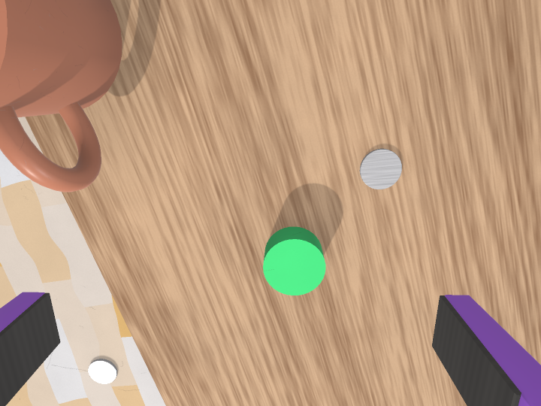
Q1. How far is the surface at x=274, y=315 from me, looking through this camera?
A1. 0.223 metres

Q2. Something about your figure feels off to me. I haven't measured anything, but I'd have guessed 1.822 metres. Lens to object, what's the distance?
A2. 0.223 metres

